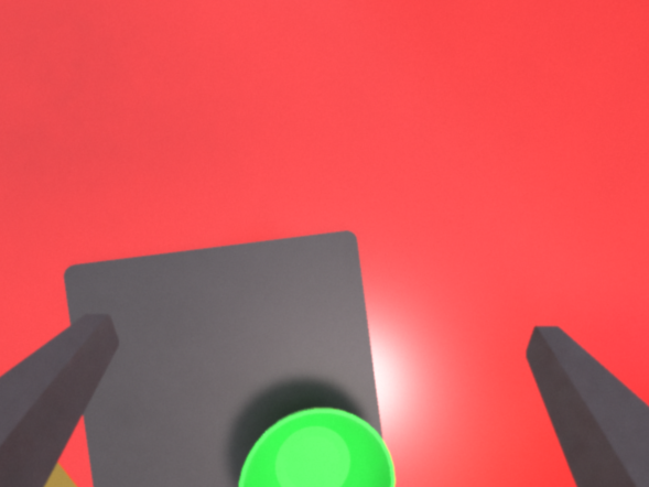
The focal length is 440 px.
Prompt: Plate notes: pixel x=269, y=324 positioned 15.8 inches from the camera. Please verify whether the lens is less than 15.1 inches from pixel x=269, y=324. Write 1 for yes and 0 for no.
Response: 0

